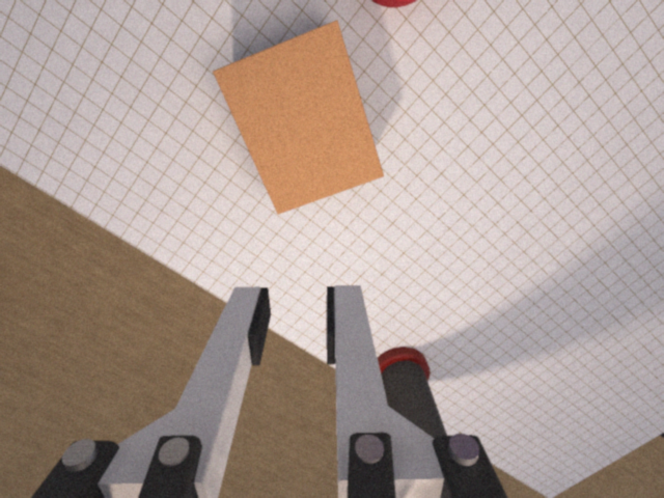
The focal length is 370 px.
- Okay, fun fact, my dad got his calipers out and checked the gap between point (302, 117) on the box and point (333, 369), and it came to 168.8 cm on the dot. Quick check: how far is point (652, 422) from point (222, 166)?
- 87.6 cm
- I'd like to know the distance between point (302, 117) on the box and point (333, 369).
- I get 168.8 cm.
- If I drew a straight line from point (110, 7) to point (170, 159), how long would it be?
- I get 15.2 cm.
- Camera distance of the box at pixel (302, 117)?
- It's 33.4 cm away.
